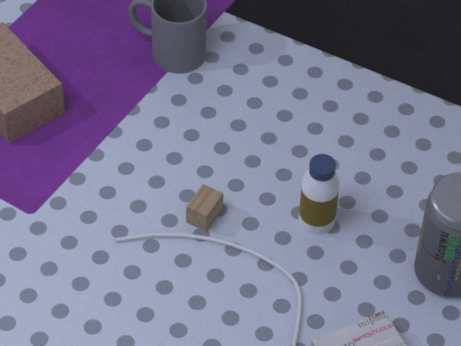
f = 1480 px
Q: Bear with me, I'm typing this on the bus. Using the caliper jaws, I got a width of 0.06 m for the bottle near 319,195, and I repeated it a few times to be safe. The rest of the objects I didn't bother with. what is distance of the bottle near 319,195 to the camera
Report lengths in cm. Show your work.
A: Real size: about 6.0 cm, as given
Edge pixels: (300, 192), (338, 196)
Size in pixels = sqrt((338 - 300)^2 + (196 - 192)^2) = 38 px
Distance from the camera = focal length * real size / size in pixels = 1480 * 6.0 / 38 = 233.7 cm
